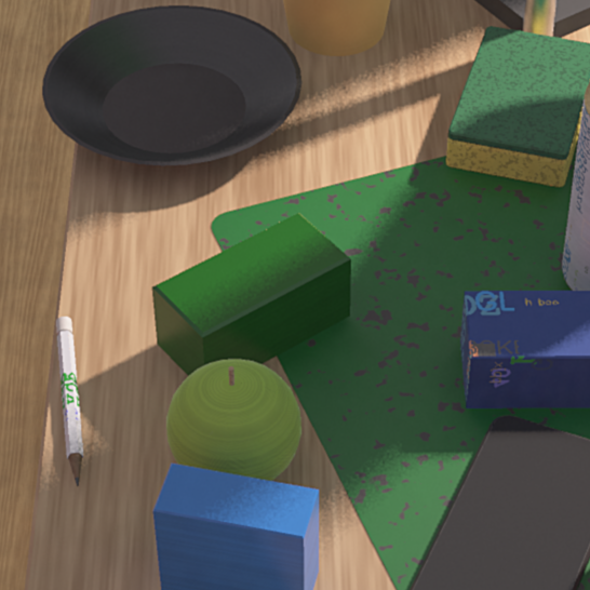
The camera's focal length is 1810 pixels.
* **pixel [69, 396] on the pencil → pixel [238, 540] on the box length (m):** 0.156
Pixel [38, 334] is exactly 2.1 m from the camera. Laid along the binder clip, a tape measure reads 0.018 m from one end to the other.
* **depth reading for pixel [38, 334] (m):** 2.1
